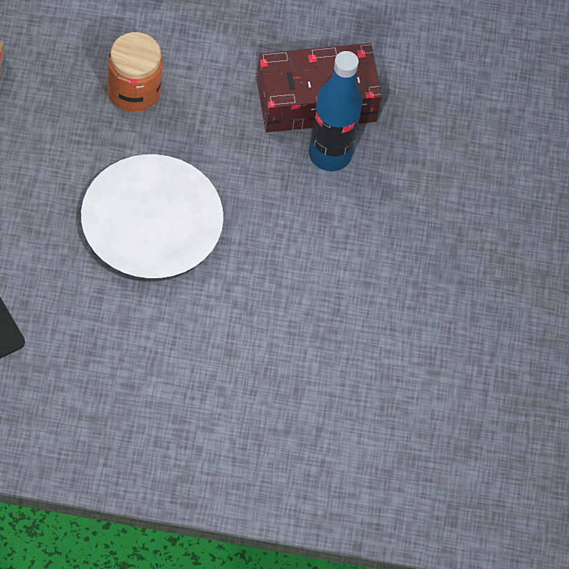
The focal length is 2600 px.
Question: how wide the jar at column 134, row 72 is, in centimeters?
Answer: Approximately 7 cm

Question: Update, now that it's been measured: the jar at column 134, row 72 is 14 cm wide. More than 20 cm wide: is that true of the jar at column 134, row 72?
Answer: No

